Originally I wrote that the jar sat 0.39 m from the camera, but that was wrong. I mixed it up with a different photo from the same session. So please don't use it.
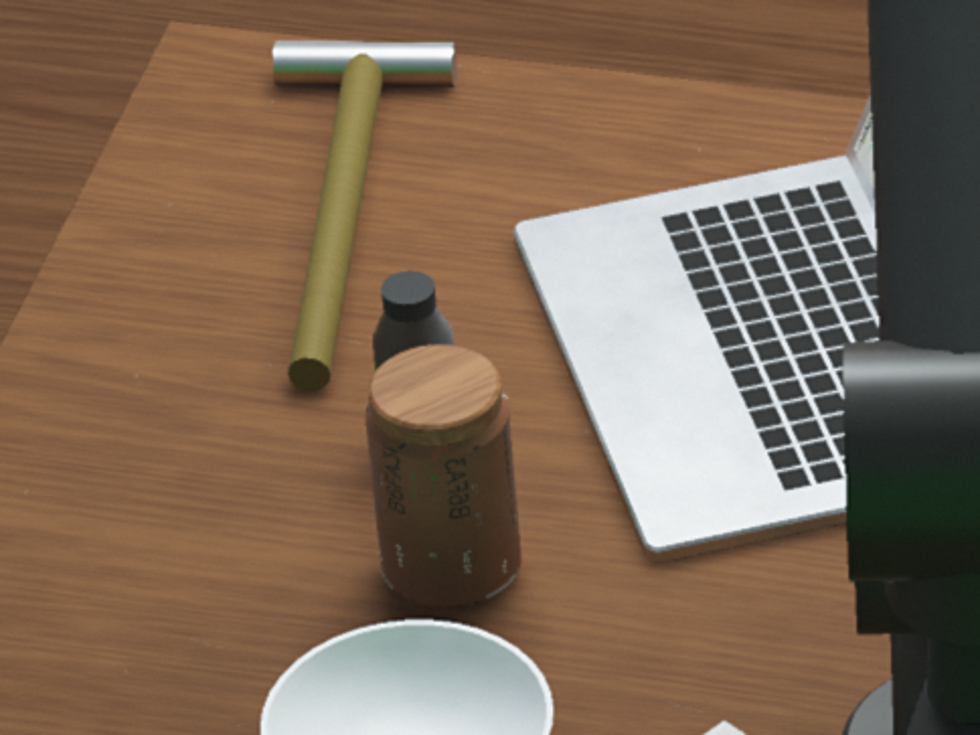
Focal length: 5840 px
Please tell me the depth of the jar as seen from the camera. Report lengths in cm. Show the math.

True size ≈ 14.6 cm
Opposite edges: (430, 347), (456, 607)
Apparent size = √((456 − 430)² + (607 − 347)²) = 261 px
Depth = focal length × true size / apparent size = 5840 × 14.6 / 261 = 326.7 cm
